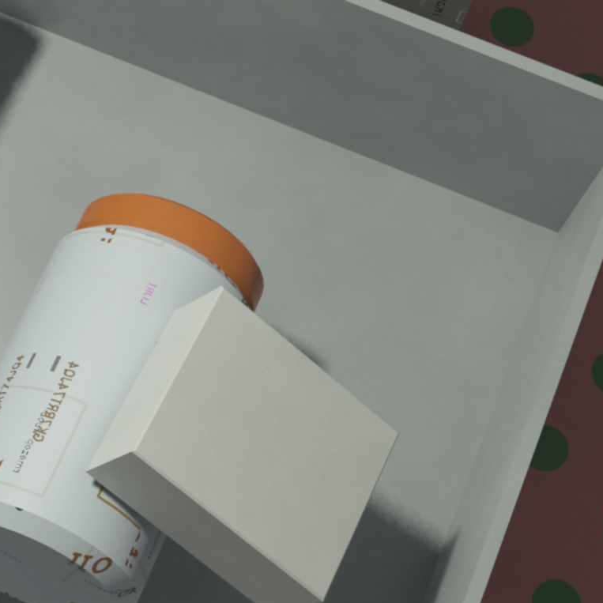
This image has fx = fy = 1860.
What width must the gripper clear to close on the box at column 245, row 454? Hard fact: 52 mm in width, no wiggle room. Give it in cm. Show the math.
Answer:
Physical size = 5.2 cm (your figure)
No estimate is needed, so the answer is 5.2 cm.
